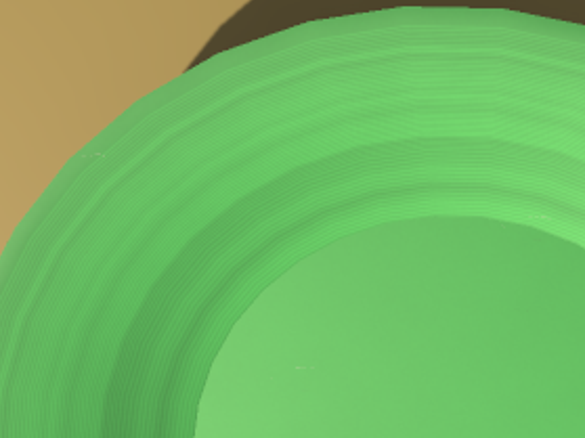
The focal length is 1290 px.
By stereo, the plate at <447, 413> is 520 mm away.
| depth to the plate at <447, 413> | 520 mm |
